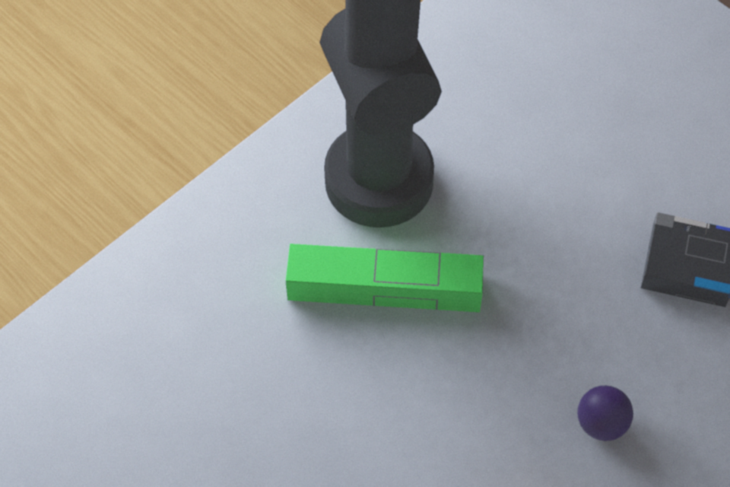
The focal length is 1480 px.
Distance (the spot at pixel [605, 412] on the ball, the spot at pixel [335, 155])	37 cm.
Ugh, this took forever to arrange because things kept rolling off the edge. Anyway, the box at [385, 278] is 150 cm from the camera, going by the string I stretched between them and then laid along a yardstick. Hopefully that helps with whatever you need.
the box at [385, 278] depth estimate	150 cm.
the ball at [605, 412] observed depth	141 cm.
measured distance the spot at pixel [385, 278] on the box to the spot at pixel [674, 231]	31 cm.
